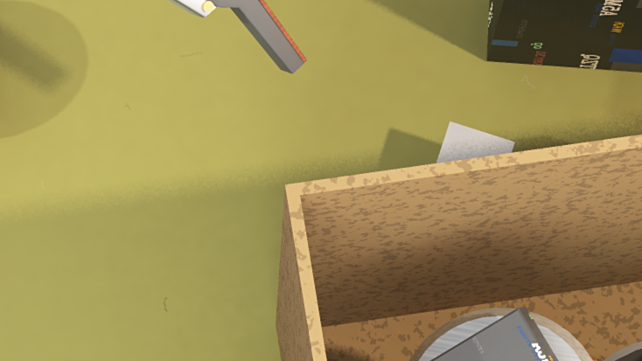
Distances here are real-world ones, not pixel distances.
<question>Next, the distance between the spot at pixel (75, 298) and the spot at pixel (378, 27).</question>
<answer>roughly 8 inches</answer>
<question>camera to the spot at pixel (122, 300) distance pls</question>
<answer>roughly 46 inches</answer>
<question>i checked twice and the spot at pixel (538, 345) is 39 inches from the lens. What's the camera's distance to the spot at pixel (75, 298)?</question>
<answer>roughly 46 inches</answer>
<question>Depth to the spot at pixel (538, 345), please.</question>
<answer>39 inches</answer>
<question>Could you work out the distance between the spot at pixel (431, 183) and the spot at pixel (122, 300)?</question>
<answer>roughly 10 inches</answer>
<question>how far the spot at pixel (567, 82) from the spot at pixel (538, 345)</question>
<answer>roughly 10 inches</answer>
